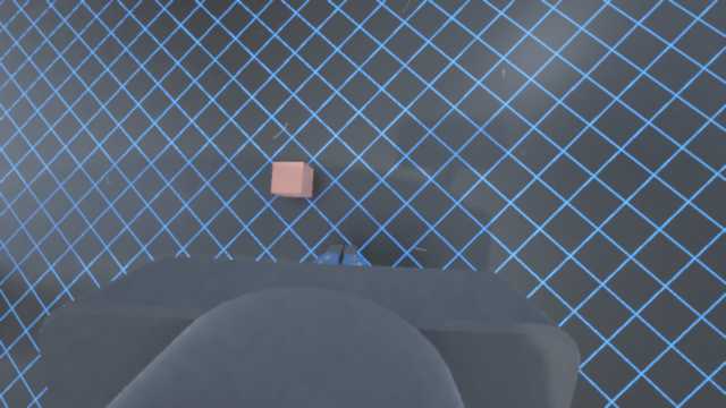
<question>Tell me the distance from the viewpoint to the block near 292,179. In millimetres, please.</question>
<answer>175 millimetres.</answer>
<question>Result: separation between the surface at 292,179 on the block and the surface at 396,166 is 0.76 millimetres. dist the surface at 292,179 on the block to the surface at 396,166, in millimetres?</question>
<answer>That 0.76 millimetres doesn't fit this picture. I'd estimate 75 millimetres.</answer>
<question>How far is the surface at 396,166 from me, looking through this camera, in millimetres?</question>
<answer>Depth: 188 millimetres.</answer>
